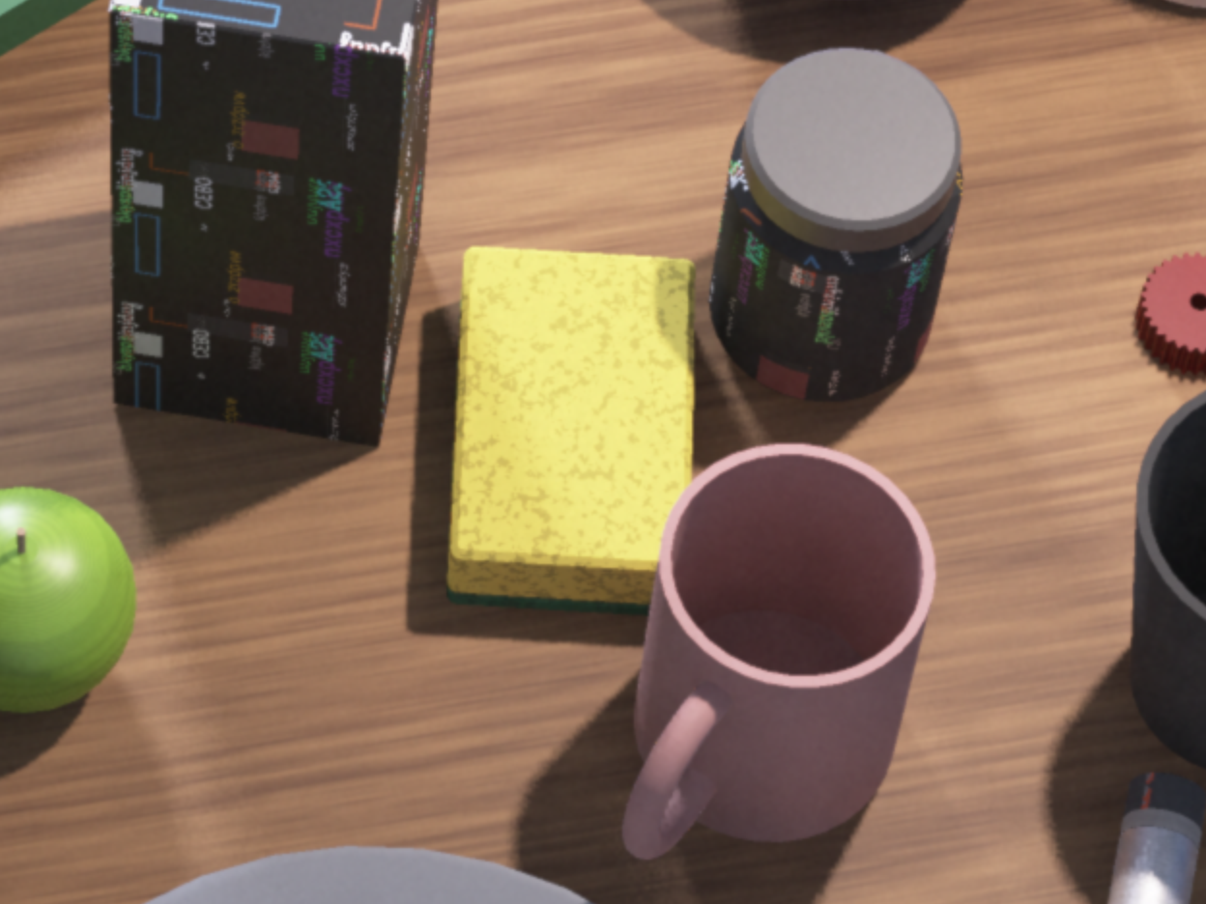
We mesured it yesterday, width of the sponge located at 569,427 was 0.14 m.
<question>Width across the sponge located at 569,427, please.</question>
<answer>0.14 m</answer>
